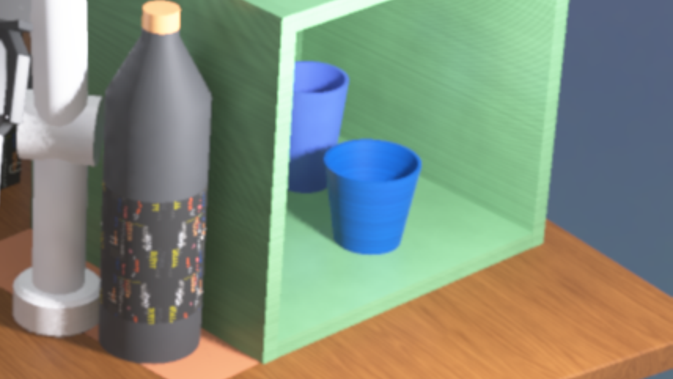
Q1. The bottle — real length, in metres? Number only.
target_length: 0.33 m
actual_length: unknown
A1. 0.32

